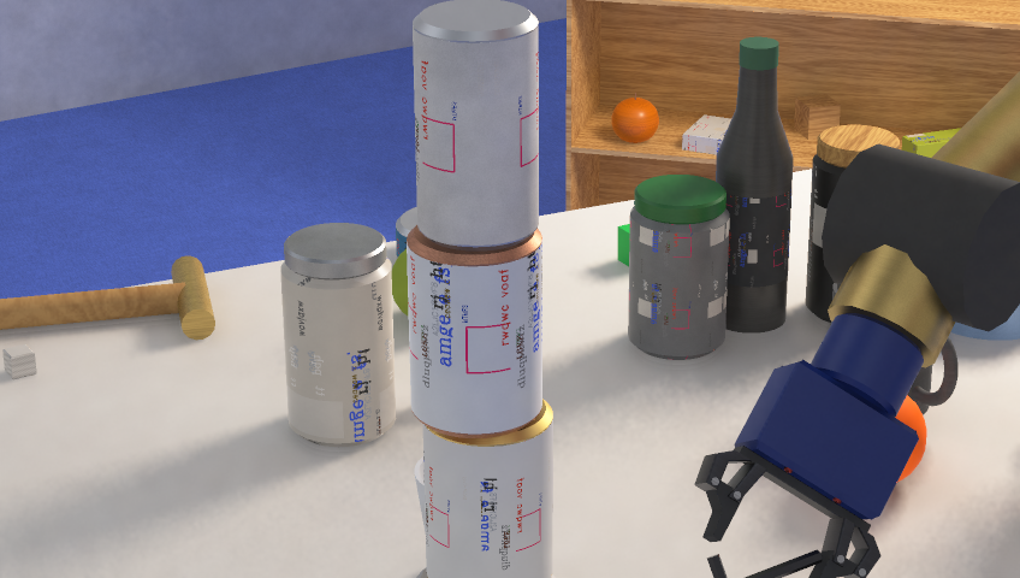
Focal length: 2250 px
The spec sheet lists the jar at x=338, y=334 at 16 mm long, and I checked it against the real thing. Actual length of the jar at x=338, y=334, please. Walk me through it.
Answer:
16 mm can't be right, so I'll go by the picture.
Distance from the camera ≈ 160.5 cm
Edges: (334, 223), (341, 445)
Size in pixels = √((341 − 334)² + (445 − 223)²) = 222 px
Real size = distance from the camera × size in pixels / focal length = 160.5 × 222 / 2250 = 15.8 cm
